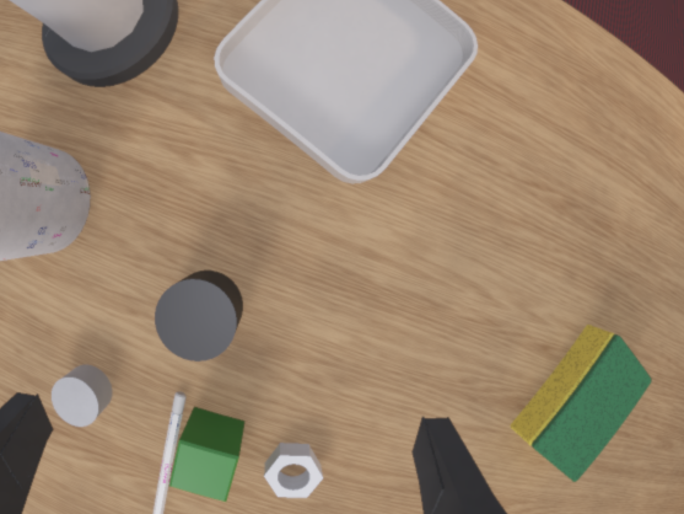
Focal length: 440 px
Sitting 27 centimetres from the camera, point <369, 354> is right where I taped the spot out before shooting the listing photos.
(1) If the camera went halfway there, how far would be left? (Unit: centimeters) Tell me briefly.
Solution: It works out to 13.5 centimetres.
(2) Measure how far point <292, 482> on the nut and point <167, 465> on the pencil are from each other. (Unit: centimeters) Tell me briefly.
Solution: Straight line: 8.4 centimetres.
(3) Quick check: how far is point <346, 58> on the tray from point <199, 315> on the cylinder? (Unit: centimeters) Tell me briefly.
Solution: 17.3 centimetres
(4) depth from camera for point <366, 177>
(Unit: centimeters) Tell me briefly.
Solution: It's 23.9 centimetres away.
